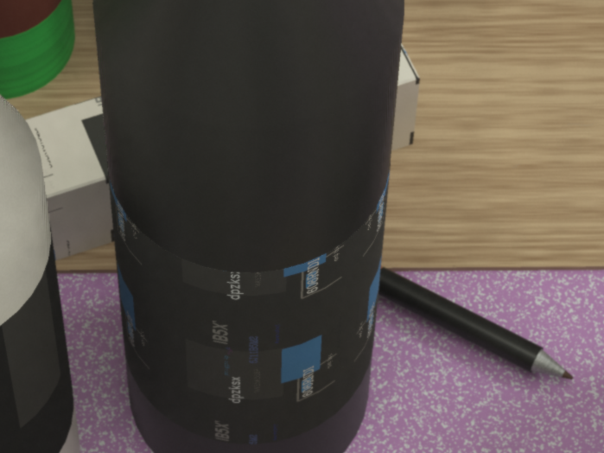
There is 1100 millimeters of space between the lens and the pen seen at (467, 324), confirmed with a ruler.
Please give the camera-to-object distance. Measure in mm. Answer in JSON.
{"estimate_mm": 1100}
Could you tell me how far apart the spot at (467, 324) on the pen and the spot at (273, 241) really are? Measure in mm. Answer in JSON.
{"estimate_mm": 236}
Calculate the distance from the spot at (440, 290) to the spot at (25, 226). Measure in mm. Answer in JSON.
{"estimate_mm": 314}
